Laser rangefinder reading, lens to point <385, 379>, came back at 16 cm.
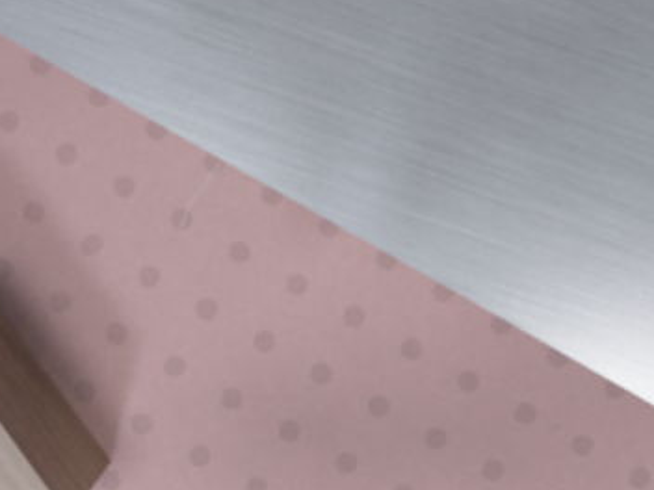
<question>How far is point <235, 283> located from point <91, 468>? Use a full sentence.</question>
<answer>The straight-line distance between point <235, 283> and point <91, 468> is 5.1 cm.</answer>
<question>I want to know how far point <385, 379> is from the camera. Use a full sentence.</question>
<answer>Along the camera's viewing axis, point <385, 379> is 16 cm out.</answer>
